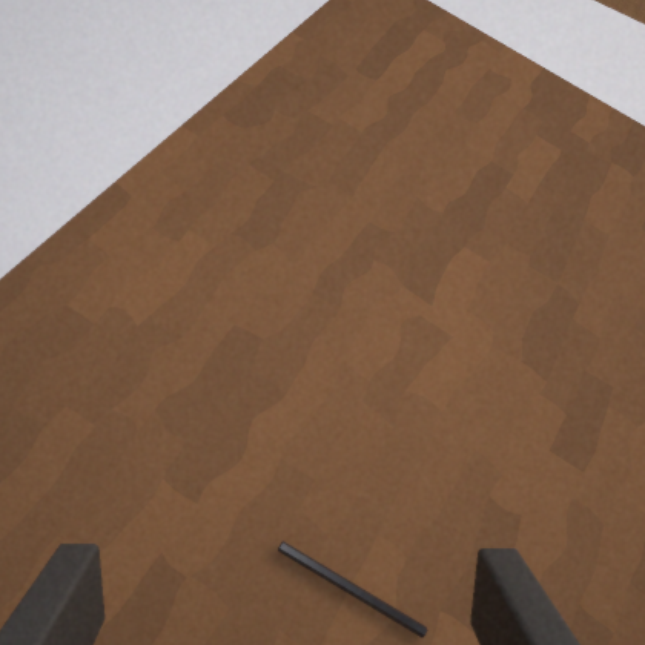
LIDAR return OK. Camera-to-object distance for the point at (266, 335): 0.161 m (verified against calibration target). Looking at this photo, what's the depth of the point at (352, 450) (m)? That's 0.15 m.
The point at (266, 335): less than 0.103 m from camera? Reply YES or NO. NO
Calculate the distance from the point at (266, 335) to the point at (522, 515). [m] 0.088 m
